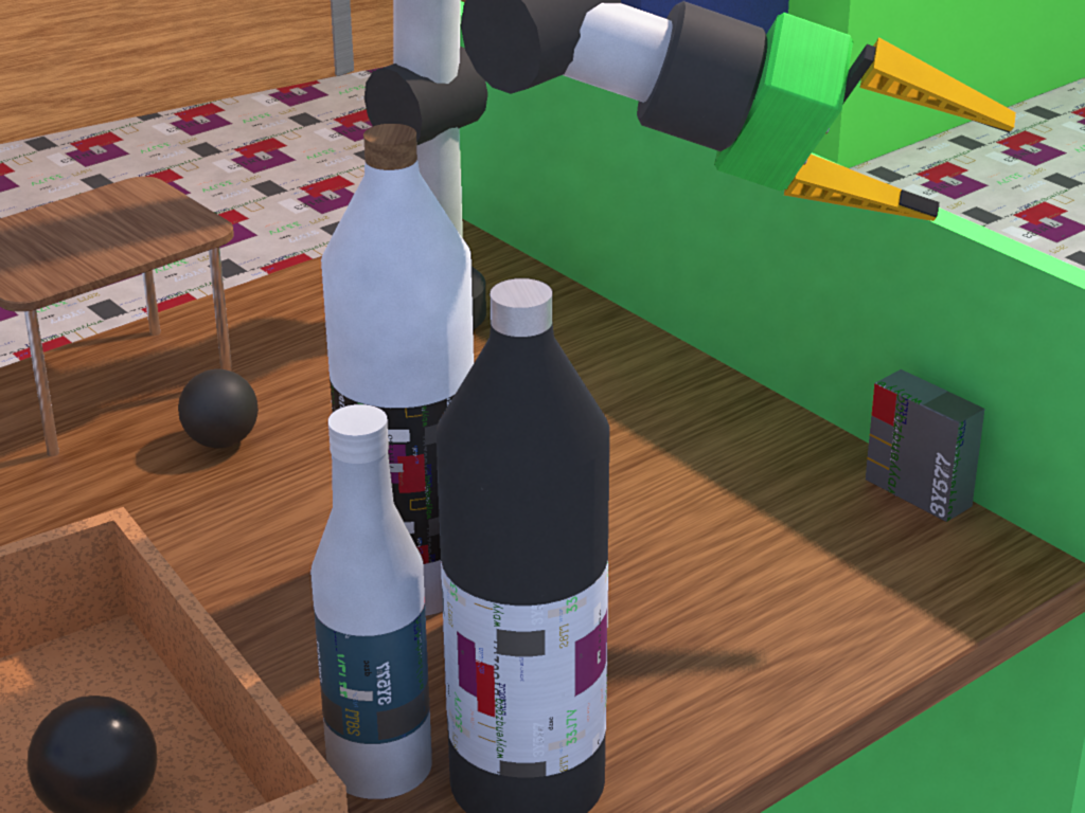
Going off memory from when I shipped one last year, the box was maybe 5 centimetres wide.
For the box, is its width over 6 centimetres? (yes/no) Yes.
